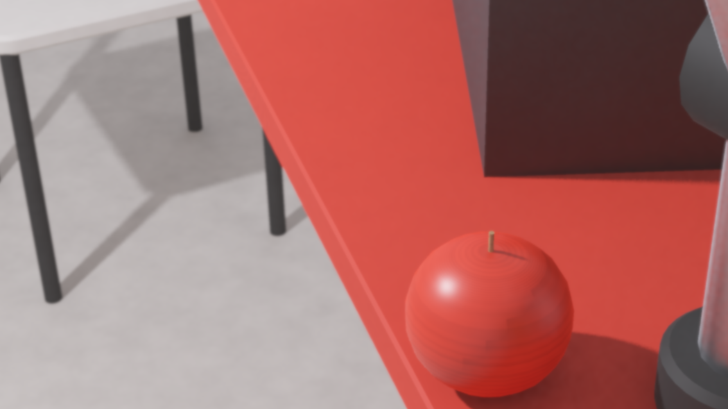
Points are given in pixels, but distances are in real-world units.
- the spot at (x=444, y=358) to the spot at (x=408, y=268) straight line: 124 millimeters
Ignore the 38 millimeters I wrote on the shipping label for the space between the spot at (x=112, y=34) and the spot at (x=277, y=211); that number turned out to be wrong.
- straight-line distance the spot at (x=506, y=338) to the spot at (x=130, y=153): 1971 millimeters
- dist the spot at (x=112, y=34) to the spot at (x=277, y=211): 840 millimeters
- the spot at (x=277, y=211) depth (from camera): 2268 millimeters
